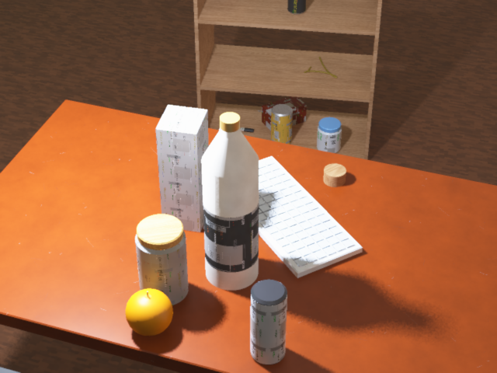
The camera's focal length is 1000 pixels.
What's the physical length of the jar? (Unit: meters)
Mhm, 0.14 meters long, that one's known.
0.14 meters.
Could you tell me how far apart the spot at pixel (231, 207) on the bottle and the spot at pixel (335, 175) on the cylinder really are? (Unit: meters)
0.42 meters.
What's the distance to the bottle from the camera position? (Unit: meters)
1.74 meters.
